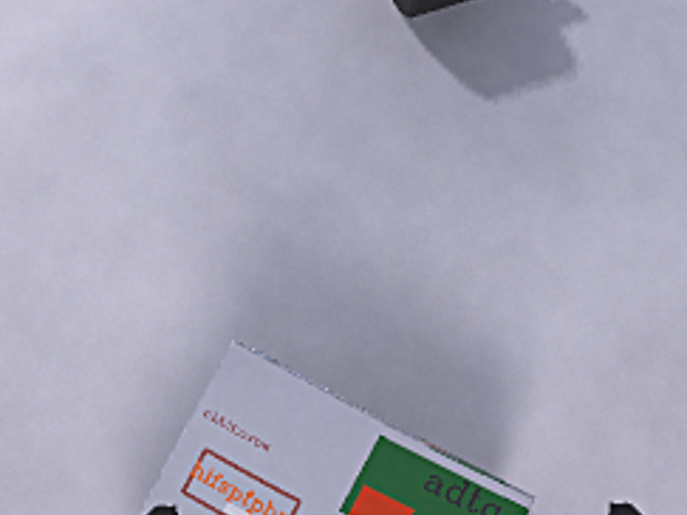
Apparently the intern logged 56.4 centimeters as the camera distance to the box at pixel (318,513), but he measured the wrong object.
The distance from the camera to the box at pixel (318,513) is 21.9 centimeters.
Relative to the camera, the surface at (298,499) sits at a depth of 21.9 centimeters.
